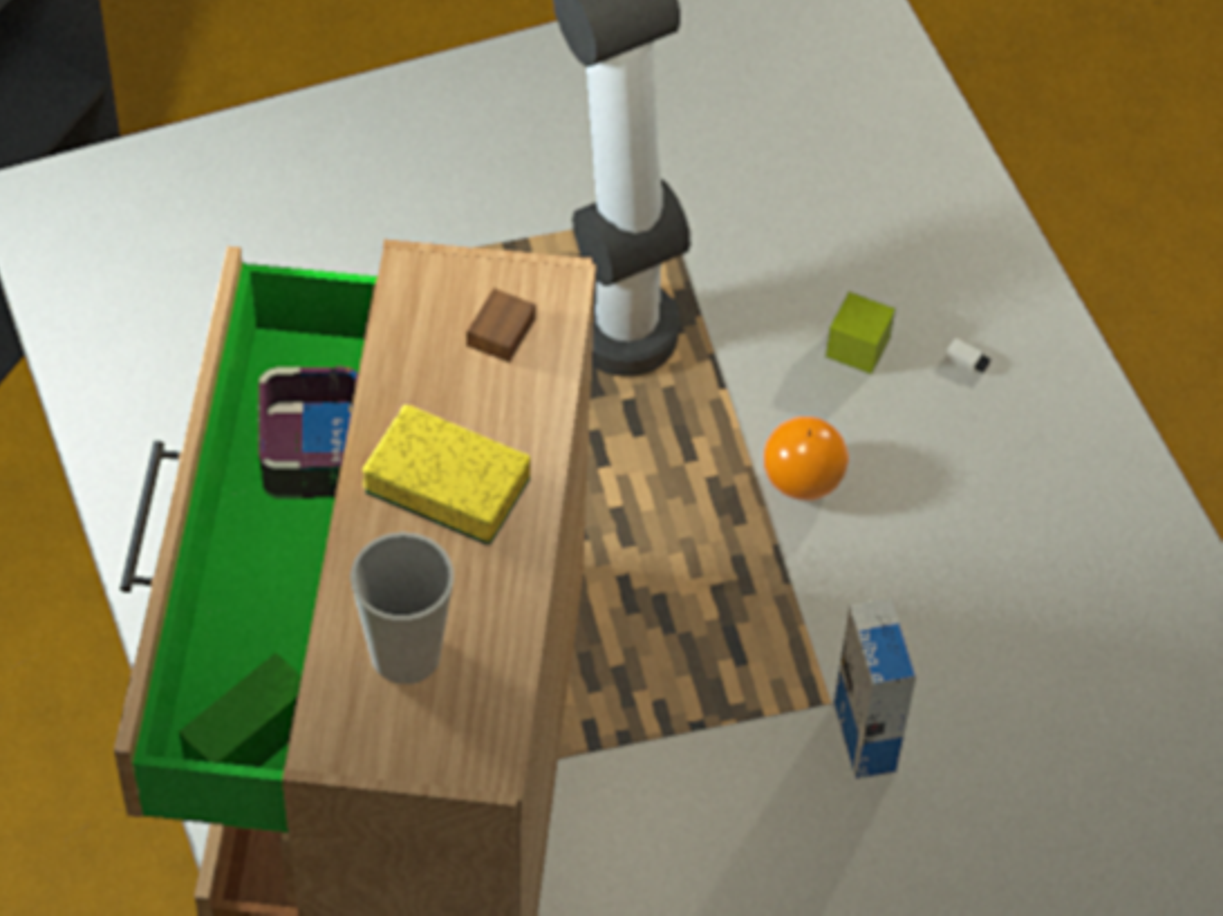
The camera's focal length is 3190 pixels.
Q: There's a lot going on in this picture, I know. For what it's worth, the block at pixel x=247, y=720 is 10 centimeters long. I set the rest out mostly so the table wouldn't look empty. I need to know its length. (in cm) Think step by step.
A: True span = 10.0 cm (from the question)
No estimate is needed, so the answer is 10.0 cm.
